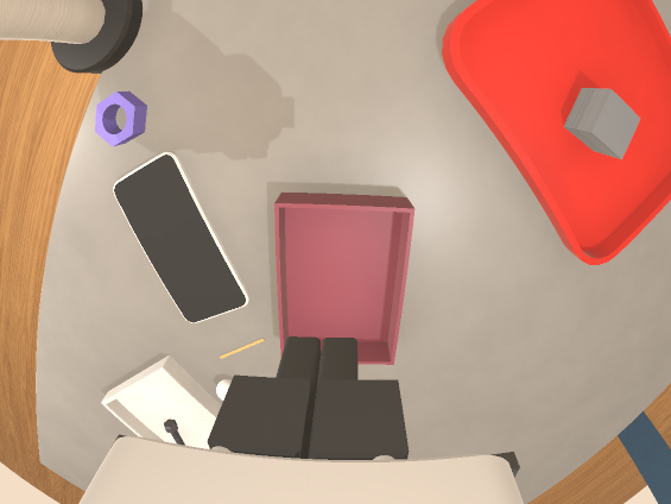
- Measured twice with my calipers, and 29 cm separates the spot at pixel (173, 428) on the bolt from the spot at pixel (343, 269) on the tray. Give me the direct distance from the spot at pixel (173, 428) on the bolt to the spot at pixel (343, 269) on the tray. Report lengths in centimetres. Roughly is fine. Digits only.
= 29
